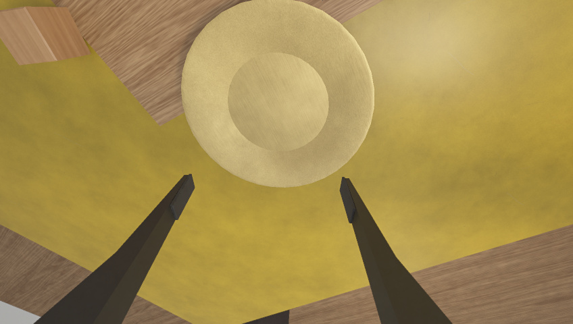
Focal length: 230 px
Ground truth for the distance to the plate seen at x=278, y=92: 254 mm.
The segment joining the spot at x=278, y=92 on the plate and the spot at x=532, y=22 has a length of 240 mm.
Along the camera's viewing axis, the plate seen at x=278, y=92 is 254 mm out.
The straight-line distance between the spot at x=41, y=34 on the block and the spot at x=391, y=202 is 429 mm.
